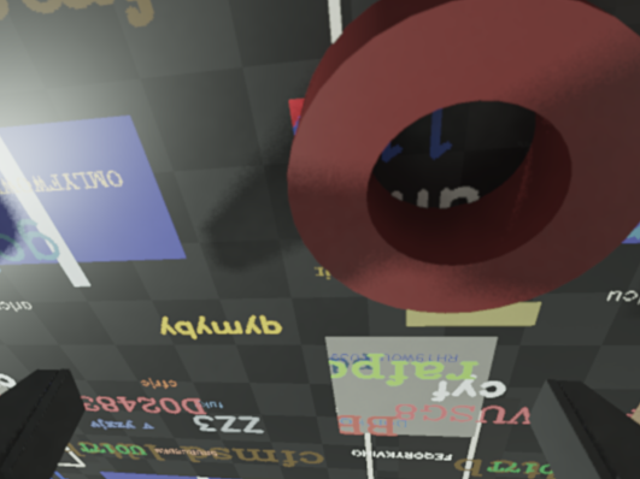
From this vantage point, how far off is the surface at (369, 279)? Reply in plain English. Roughly 8.9 cm.
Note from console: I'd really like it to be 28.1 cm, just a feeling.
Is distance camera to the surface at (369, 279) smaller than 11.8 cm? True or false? true
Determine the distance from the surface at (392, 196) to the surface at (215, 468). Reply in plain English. About 16.2 cm.
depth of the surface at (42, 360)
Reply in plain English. That's 15.2 cm.
